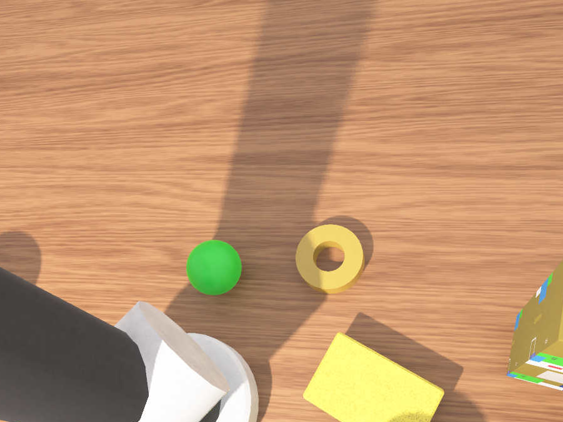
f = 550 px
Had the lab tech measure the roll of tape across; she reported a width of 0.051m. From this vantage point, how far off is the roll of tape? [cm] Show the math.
Physical size = 5.1 cm (your figure)
Edge pixels: (306, 282), (354, 235)
Size in the image = √((354 − 306)² + (282 − 235)²) = 67 px
Distance from the camera = focal length × physical size / size in the image = 550 × 5.1 / 67 = 41.9 cm
